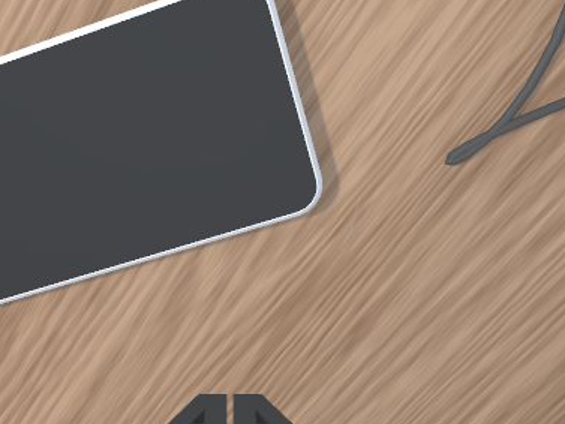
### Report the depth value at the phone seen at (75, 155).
19.3 centimetres.

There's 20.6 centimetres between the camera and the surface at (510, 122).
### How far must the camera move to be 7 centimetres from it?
13.6 centimetres.

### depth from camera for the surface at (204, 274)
21.9 centimetres.

